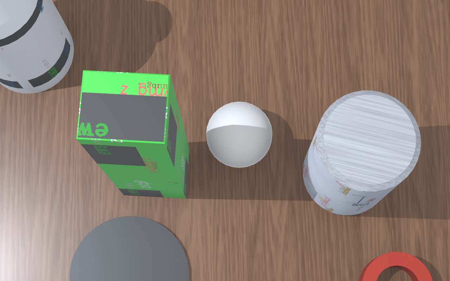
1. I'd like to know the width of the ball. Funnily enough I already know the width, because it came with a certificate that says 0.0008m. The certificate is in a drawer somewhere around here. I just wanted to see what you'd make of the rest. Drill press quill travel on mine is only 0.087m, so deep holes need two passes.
Roughly 0.048m. The 0.0008m figure must have the wrong number or unit.
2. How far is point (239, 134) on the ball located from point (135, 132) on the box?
0.164m
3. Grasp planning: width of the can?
0.064m
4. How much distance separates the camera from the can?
0.527m
